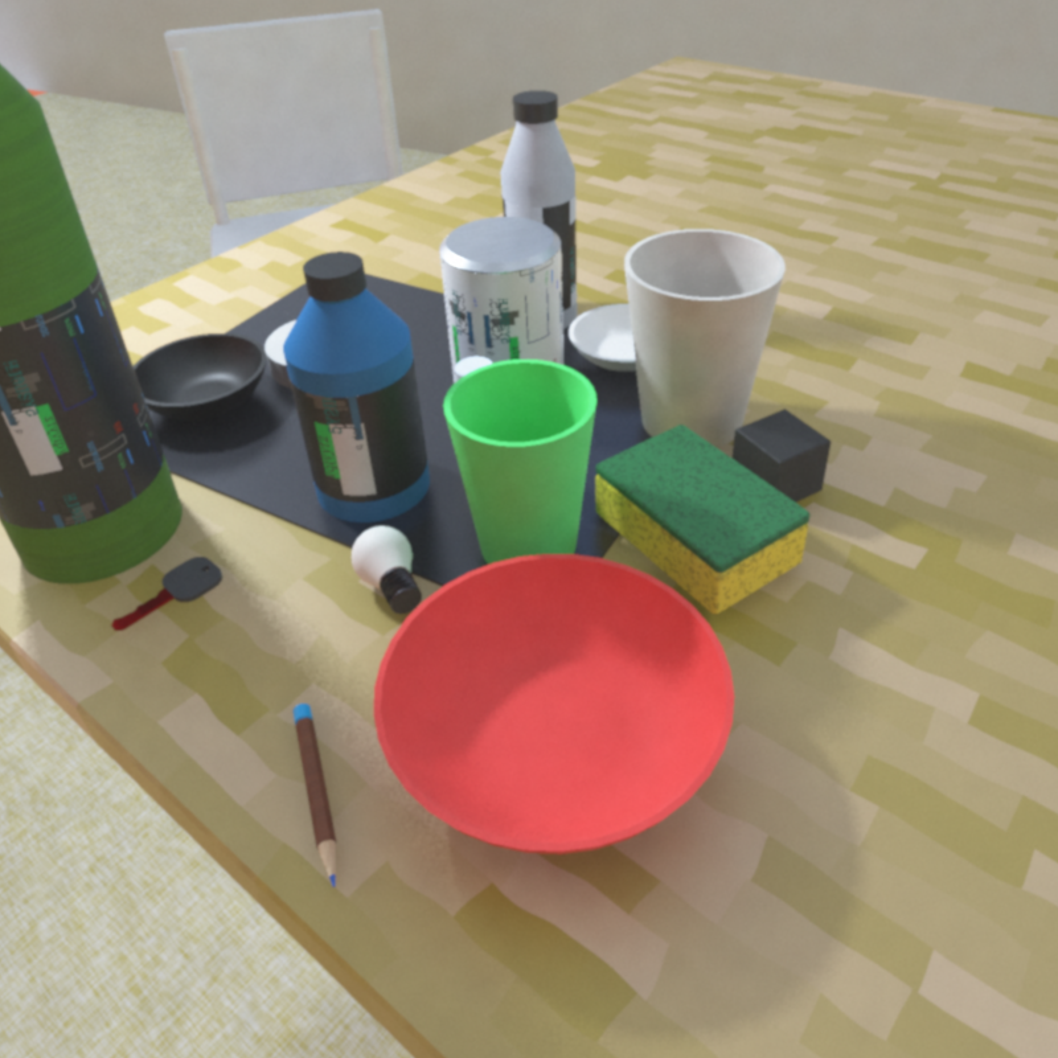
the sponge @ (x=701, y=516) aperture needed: 69 millimeters
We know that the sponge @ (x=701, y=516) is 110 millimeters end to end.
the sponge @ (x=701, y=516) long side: 110 millimeters
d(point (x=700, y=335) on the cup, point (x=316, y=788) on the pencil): 314 millimeters
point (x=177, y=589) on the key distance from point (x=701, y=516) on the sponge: 293 millimeters
